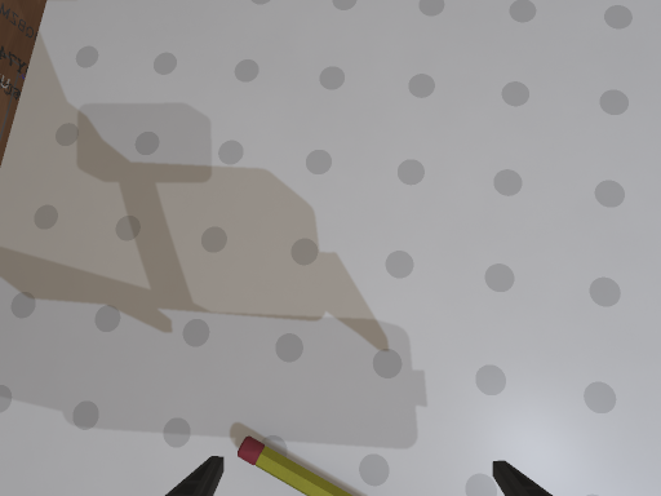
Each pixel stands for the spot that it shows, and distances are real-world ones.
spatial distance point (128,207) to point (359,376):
15.3 centimetres.
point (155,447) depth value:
20.9 centimetres.
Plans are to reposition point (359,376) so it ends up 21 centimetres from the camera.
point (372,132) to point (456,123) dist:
4.4 centimetres.
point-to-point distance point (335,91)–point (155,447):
20.5 centimetres.
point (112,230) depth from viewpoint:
23.1 centimetres.
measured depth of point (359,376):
20.6 centimetres.
